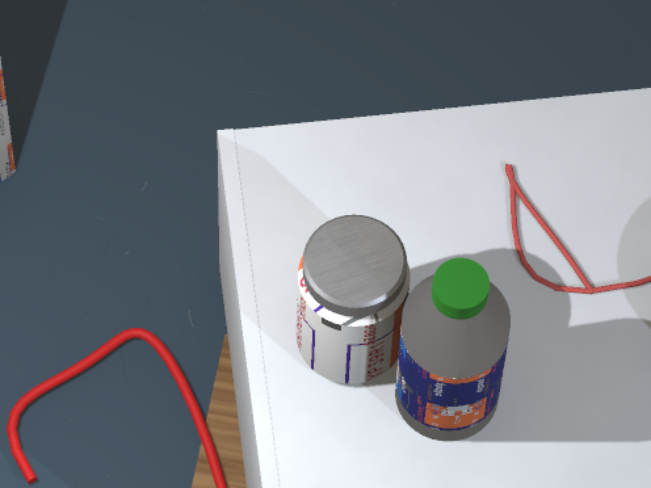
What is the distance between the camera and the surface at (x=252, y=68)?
2.18 m
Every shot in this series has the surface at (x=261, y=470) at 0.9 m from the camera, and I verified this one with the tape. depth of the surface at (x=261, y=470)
0.9 m
